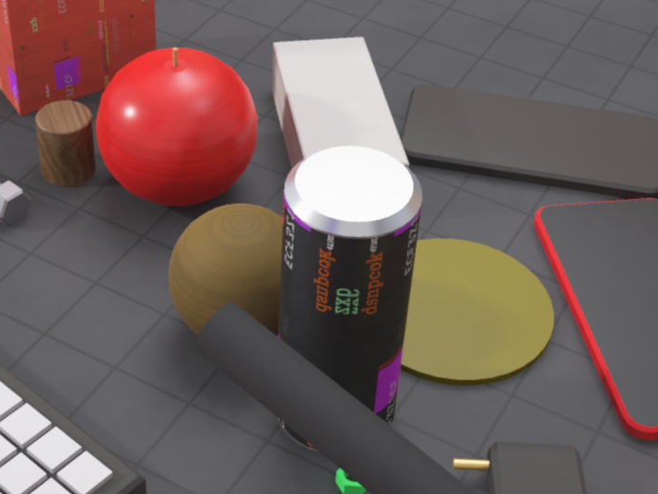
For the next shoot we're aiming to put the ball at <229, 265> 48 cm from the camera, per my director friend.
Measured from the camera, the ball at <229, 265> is 58 cm away.
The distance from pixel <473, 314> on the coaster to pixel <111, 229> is 19 cm.
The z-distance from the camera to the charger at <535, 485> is 55 cm.
